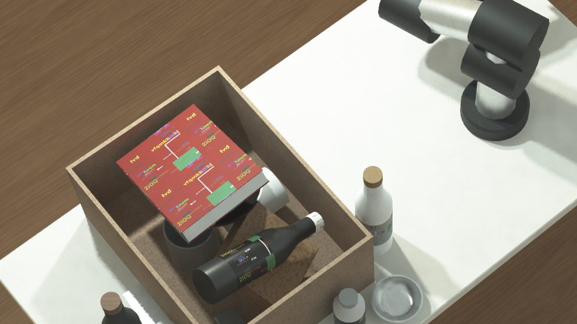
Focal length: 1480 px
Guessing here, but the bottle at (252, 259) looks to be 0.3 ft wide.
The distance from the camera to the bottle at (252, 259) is 7.3 ft.
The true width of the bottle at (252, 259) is 0.2 ft.
